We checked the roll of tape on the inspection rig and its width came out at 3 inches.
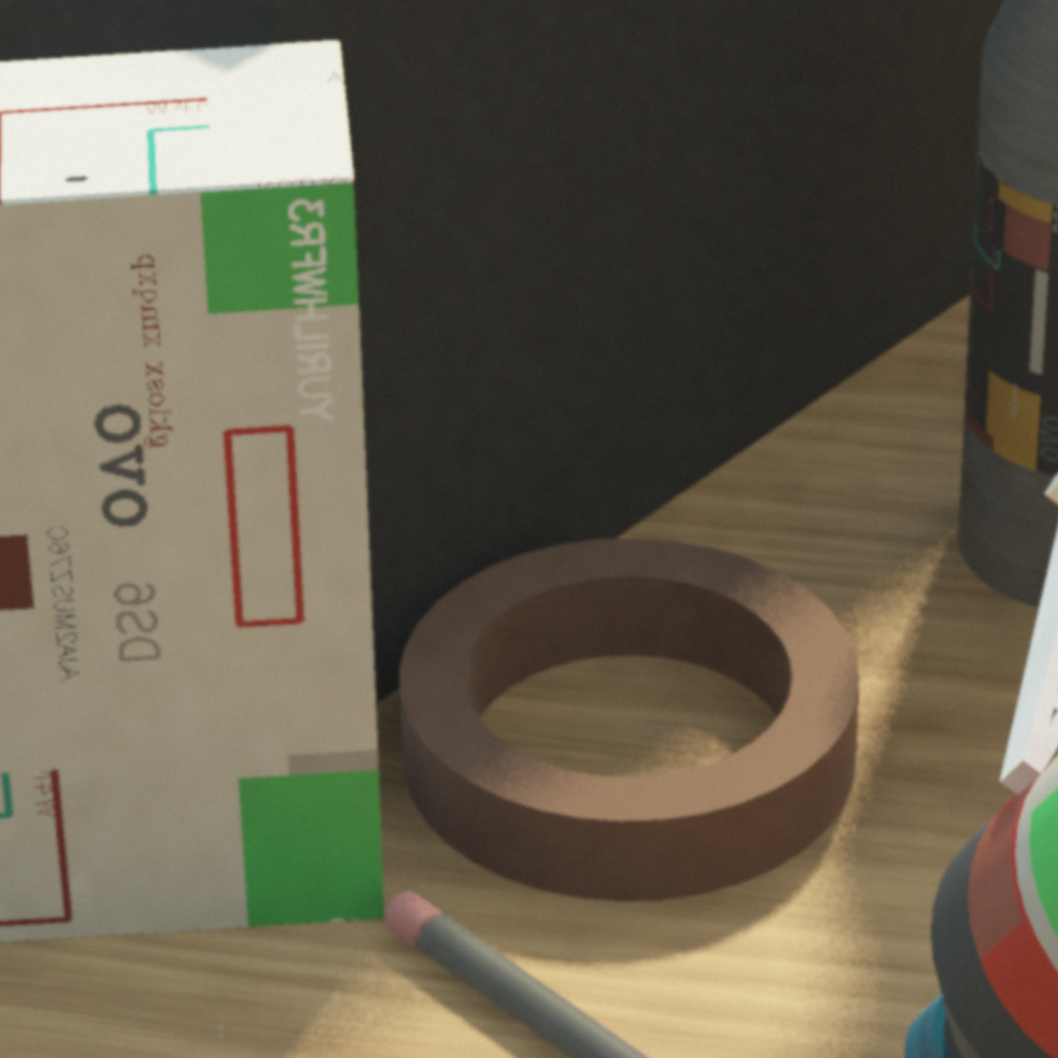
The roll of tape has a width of 3 inches.
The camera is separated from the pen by 31 inches.
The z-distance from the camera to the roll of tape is 31 inches.
